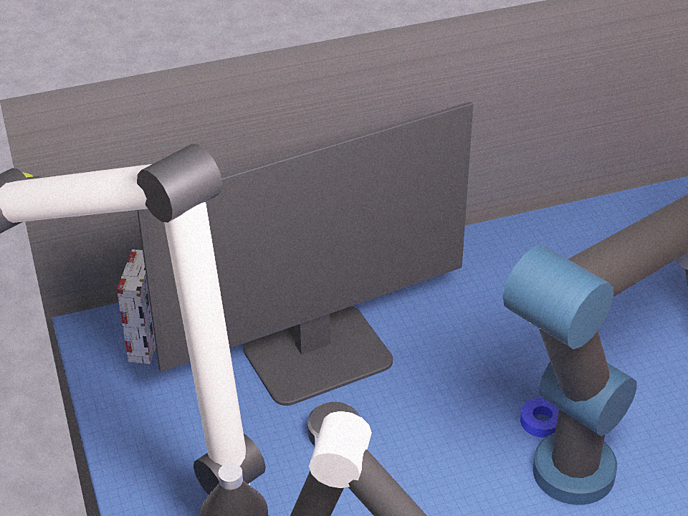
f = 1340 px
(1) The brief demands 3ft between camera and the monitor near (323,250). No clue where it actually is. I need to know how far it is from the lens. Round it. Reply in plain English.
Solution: It's roughly 7ft from the lens.
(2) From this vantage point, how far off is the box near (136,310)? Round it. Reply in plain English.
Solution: Estimated at 7ft.
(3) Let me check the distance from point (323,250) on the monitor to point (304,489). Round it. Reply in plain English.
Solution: Approximately 2ft.
